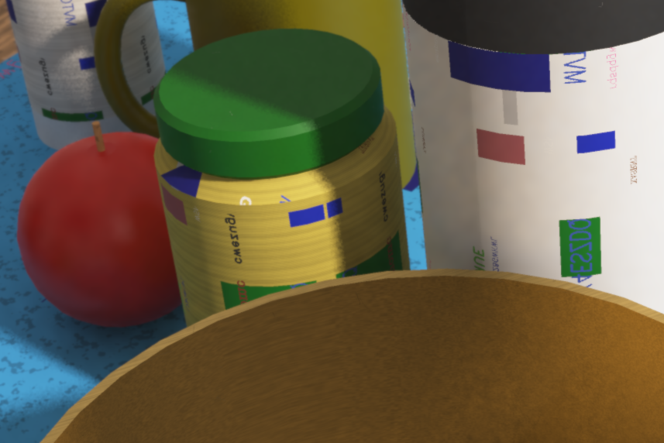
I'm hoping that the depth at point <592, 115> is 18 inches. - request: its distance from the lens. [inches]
Approximately 14.5 inches
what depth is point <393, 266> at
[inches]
Approximately 18.1 inches
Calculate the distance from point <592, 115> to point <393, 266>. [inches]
Approximately 4.2 inches
